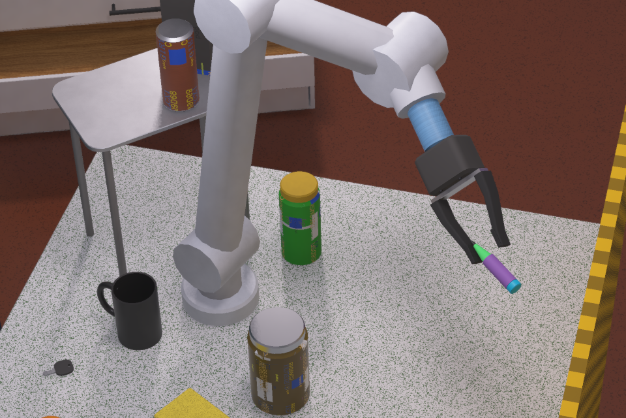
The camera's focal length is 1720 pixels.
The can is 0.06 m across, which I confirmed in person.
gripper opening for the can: 0.06 m.
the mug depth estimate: 2.92 m.
